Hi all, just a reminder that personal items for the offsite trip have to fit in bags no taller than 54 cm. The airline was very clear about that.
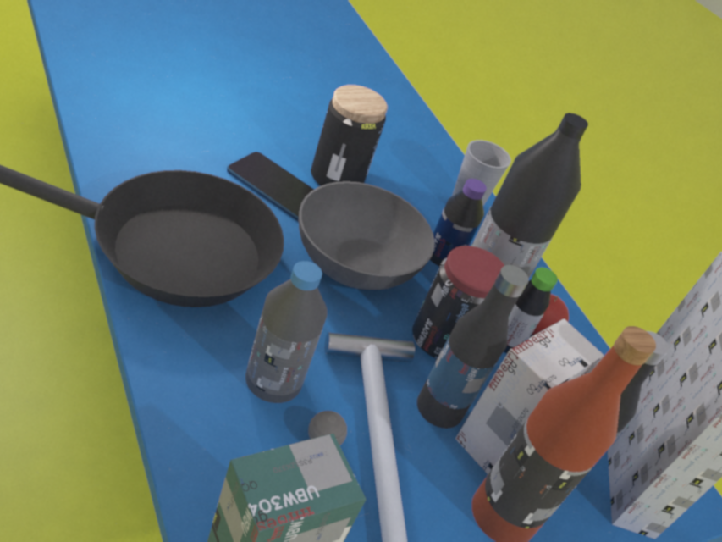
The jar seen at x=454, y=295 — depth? 93.6 cm
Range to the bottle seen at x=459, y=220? 108.9 cm
